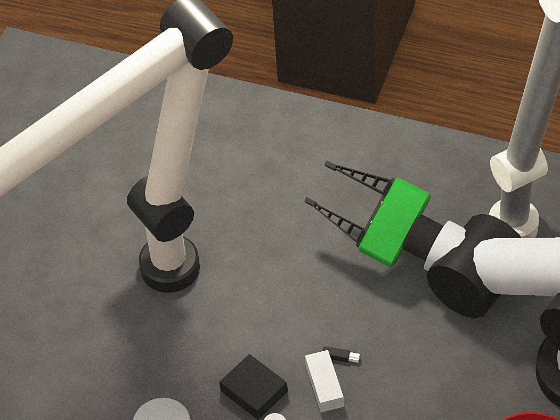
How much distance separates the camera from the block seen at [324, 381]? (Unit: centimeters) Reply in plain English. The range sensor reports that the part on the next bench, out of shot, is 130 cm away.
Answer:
Roughly 270 cm from the viewpoint.
